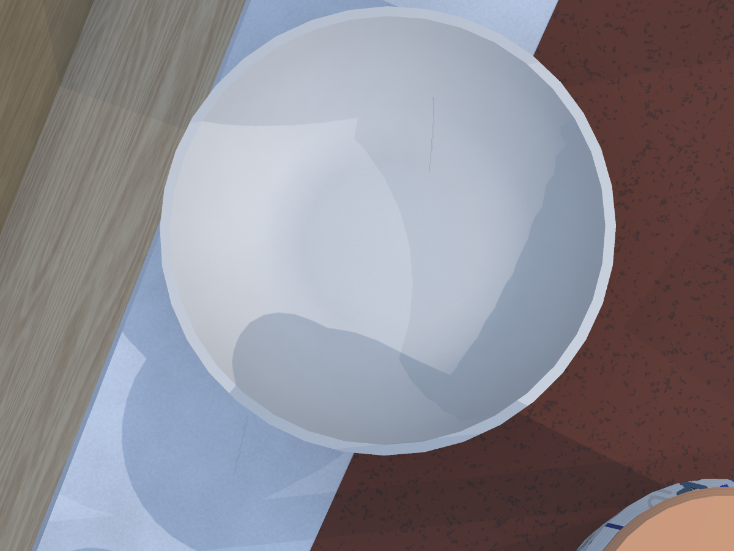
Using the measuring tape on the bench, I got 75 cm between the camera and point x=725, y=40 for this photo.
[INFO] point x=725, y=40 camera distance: 75 cm
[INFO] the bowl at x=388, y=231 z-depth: 74 cm
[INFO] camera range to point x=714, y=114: 75 cm
